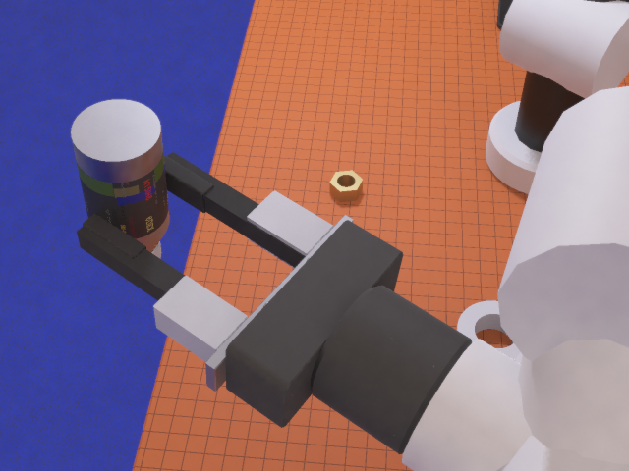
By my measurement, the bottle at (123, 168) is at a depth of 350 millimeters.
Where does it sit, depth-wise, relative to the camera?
350 millimeters
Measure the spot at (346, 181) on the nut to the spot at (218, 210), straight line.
approx. 280 millimeters
